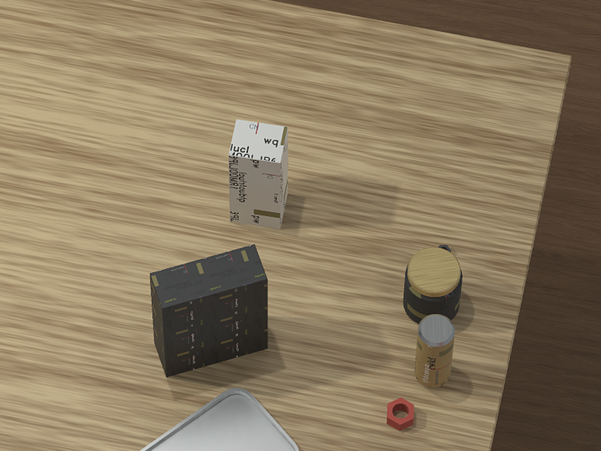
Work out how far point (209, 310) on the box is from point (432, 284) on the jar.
0.34 m
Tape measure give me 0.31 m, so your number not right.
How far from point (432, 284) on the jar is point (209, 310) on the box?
The answer is 0.31 m.
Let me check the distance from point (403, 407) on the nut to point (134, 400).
I get 0.36 m.
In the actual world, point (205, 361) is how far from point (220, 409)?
0.07 m
